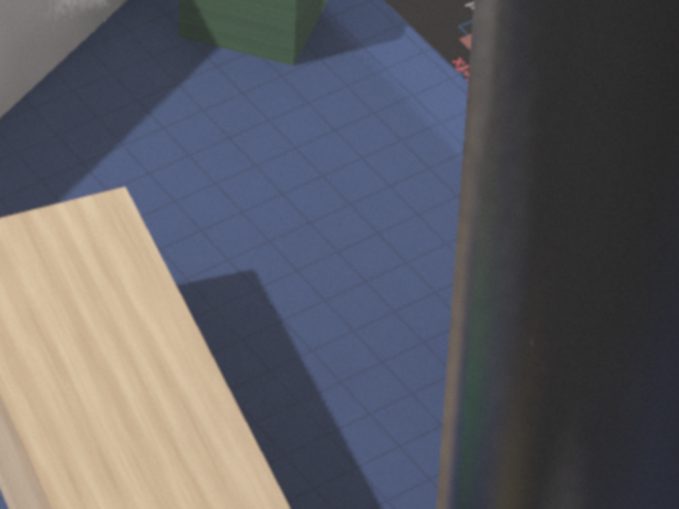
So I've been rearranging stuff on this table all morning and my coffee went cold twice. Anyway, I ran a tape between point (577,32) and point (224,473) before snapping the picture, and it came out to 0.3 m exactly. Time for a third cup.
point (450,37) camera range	1.88 m.
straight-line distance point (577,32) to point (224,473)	0.3 m.
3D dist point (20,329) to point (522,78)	0.31 m.
